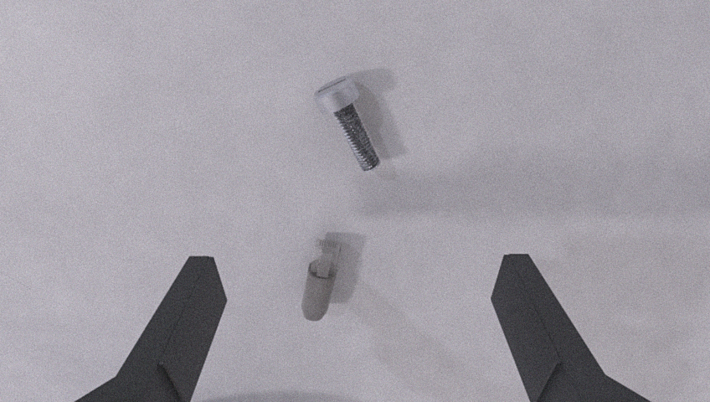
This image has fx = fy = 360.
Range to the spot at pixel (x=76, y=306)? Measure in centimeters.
19.9cm

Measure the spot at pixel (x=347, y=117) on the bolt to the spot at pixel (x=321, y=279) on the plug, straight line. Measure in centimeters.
7.7cm

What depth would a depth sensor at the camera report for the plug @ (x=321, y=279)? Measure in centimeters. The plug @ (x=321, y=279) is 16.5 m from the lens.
That 16.5 m doesn't fit this picture. I'd estimate 16.5cm.

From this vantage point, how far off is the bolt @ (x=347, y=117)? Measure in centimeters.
12.6cm

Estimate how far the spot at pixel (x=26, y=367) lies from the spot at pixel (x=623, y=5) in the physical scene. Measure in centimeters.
36.1cm

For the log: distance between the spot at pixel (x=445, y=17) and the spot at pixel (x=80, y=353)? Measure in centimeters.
27.2cm

